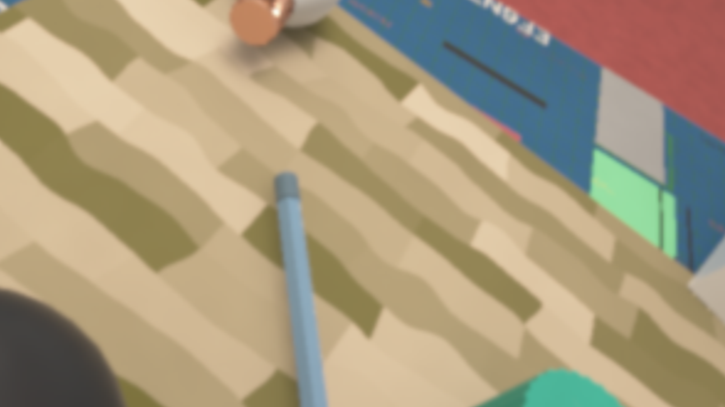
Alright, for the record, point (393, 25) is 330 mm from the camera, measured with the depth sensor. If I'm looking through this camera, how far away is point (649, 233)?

329 mm

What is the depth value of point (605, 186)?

334 mm

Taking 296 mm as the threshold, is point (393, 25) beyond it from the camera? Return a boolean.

true

